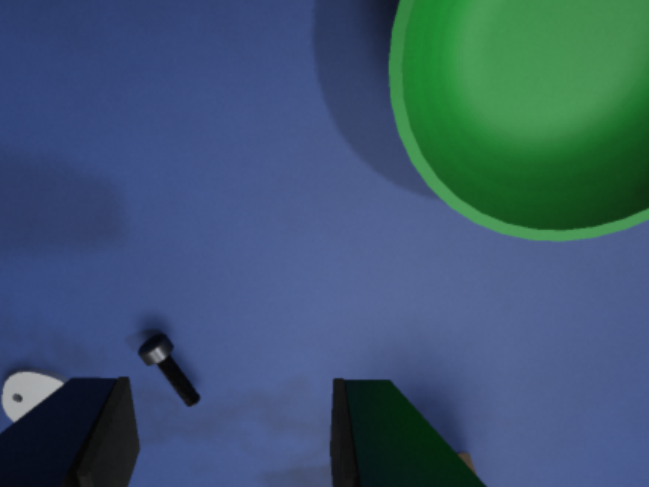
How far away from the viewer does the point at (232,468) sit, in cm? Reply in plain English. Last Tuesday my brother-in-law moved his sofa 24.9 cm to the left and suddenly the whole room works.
Along the camera's viewing axis, the point at (232,468) is 22 cm out.
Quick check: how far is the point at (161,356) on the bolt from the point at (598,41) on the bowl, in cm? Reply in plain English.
The segment joining the point at (161,356) on the bolt and the point at (598,41) on the bowl has a length of 15.6 cm.
